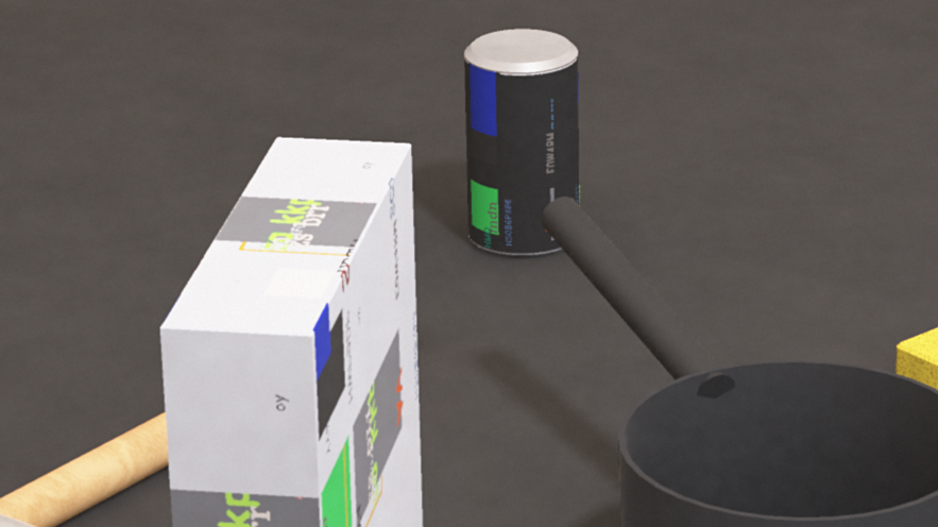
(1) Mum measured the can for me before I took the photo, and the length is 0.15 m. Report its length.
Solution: 0.15 m
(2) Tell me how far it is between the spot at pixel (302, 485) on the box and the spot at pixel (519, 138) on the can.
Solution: roughly 0.85 m
